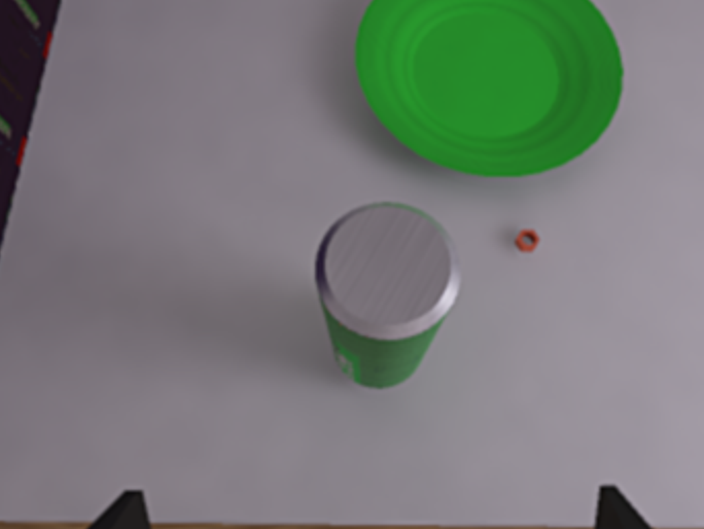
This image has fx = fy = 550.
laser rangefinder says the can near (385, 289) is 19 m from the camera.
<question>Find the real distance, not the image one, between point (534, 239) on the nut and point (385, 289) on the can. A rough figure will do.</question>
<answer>approx. 18 centimetres</answer>
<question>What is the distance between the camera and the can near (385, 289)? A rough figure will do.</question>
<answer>19 m can't be right. It looks like about 19 centimetres.</answer>
